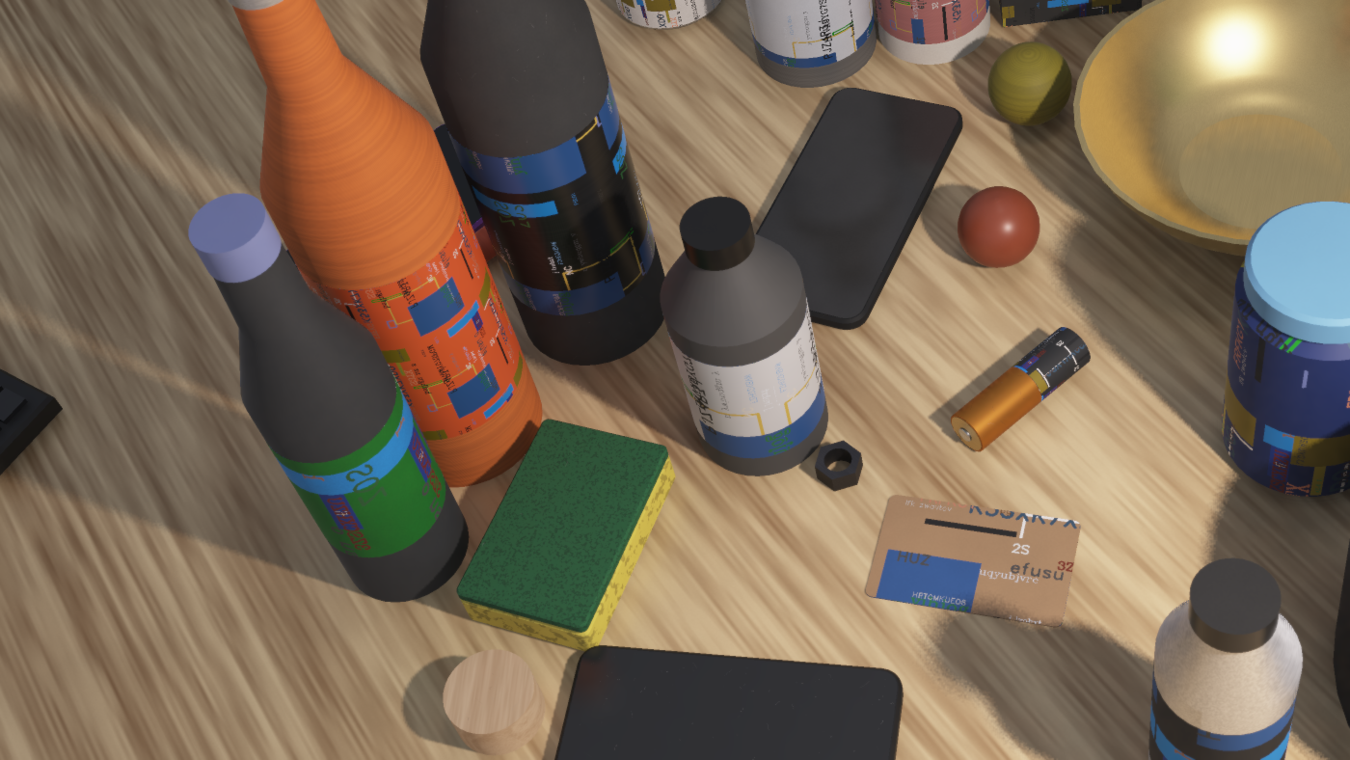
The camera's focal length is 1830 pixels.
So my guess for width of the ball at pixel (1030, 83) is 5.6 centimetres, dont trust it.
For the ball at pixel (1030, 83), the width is 4.1 centimetres.
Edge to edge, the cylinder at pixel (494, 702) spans 4 centimetres.
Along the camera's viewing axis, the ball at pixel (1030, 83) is 92.1 centimetres out.
